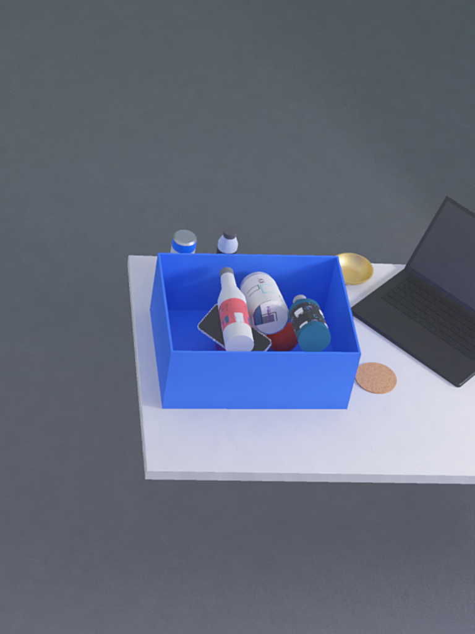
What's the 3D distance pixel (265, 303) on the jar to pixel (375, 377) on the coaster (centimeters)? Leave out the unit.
32
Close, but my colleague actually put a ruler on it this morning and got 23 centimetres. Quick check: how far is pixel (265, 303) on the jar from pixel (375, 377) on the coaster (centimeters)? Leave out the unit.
23
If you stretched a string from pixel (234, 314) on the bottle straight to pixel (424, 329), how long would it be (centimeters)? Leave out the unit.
38
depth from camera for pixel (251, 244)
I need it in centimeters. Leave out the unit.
400
